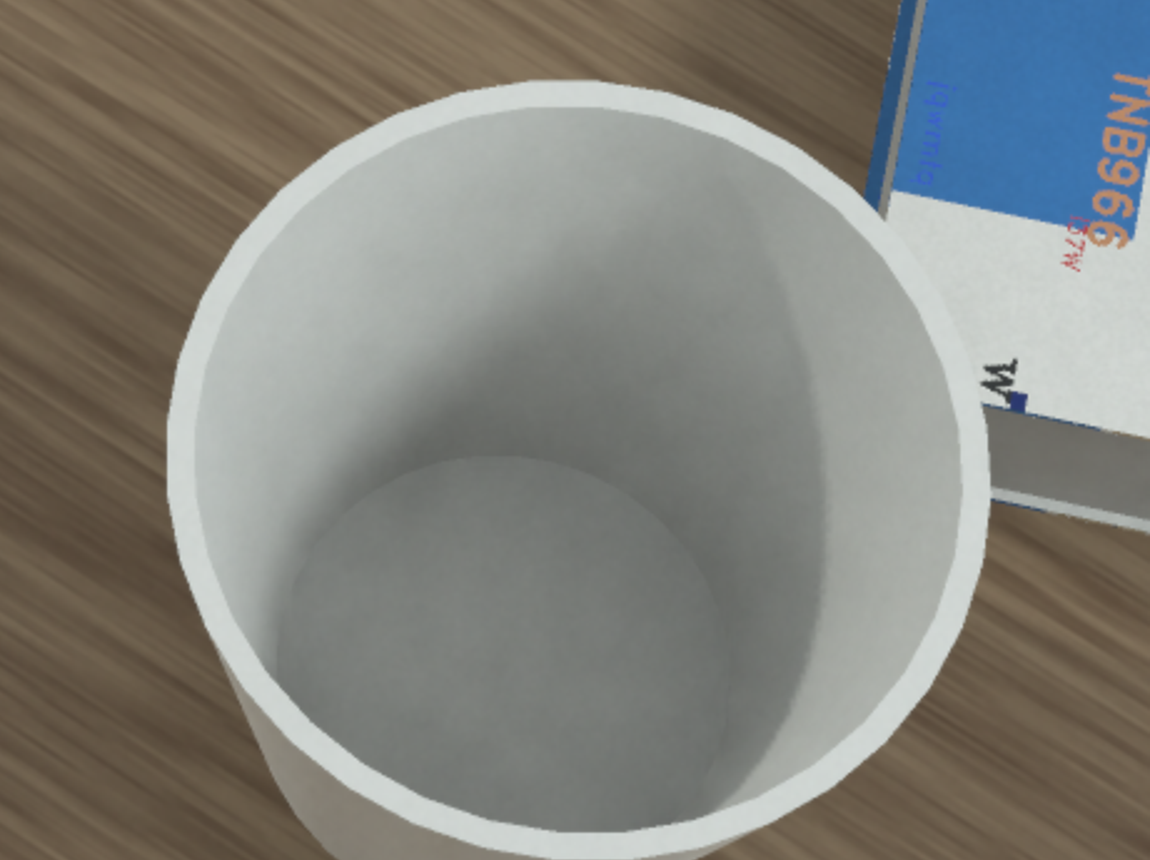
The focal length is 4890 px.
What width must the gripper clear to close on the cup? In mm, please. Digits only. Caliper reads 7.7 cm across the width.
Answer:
77
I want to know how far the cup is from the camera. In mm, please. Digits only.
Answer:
533
